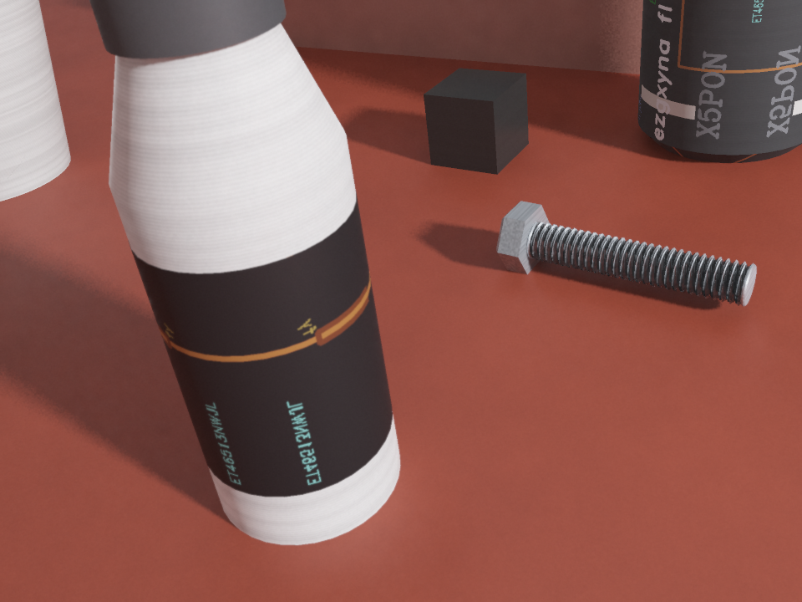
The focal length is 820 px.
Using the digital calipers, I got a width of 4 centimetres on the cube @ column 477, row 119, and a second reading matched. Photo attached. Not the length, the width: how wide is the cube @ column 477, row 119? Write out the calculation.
True span ≈ 4.0 cm (given)
No estimate is needed, so the answer is 4.0 cm.
